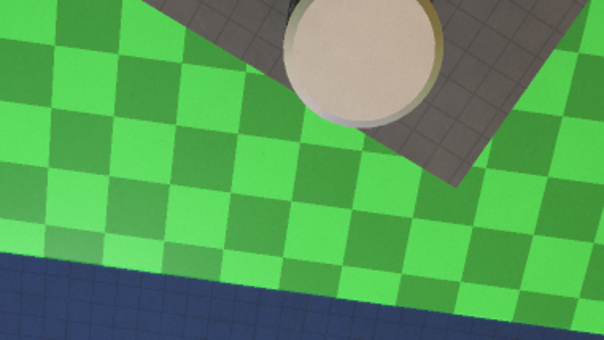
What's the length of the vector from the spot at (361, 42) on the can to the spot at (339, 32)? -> About 1 cm.
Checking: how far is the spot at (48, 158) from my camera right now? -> About 51.4 cm.
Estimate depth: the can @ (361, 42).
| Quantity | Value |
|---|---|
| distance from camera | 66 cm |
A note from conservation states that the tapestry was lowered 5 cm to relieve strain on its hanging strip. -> 66 cm.
